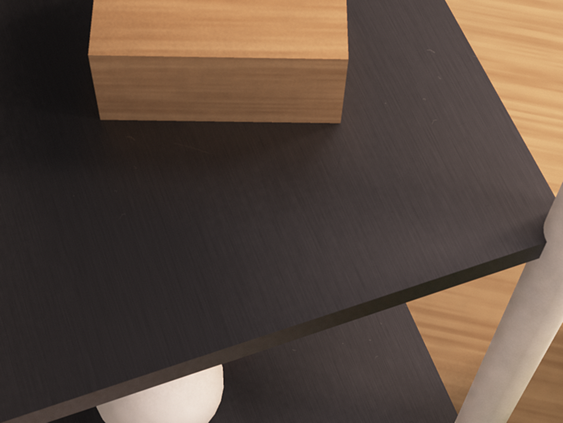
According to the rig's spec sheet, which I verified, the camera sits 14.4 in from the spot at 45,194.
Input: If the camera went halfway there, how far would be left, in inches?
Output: 7.2 in
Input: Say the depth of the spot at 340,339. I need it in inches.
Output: 22 in
